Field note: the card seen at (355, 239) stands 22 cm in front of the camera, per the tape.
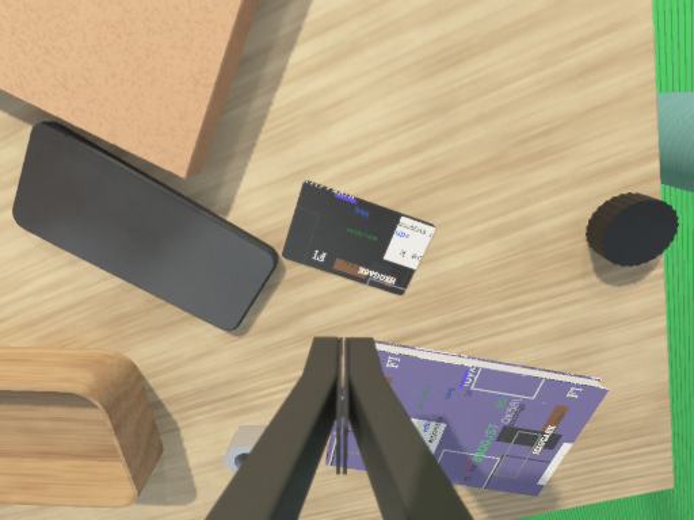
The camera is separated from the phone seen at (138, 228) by 21 cm.
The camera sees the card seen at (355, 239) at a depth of 22 cm.
